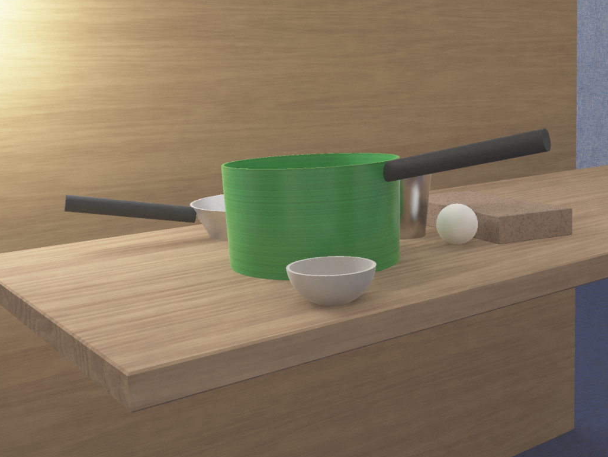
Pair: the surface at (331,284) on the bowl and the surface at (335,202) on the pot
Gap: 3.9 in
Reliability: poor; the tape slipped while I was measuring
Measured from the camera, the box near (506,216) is 35.6 in away.
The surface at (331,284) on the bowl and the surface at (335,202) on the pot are 5.3 in apart.
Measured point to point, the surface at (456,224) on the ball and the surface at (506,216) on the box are 2.5 in apart.
